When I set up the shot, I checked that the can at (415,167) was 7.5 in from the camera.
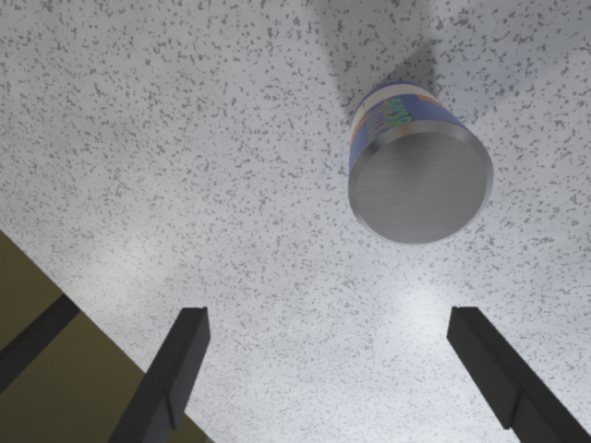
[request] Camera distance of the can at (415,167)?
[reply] 7.5 in
